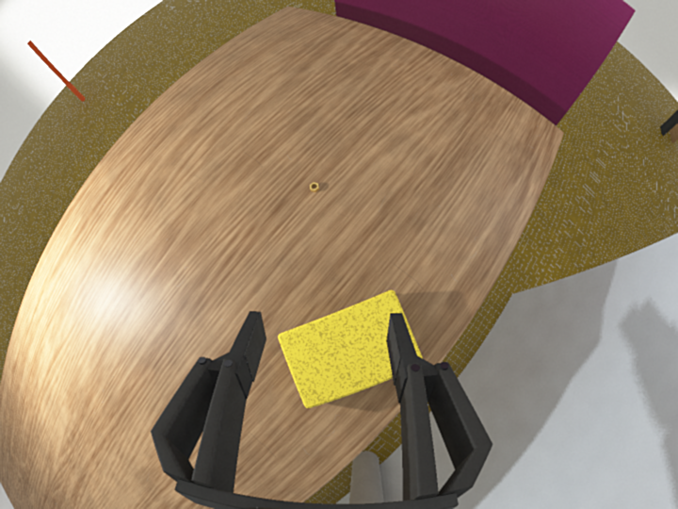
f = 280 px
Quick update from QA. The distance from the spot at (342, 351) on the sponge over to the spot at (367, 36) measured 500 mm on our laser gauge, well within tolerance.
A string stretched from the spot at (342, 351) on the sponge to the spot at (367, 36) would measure 500 mm.
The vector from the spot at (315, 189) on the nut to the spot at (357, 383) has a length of 203 mm.
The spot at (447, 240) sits 278 mm from the camera.
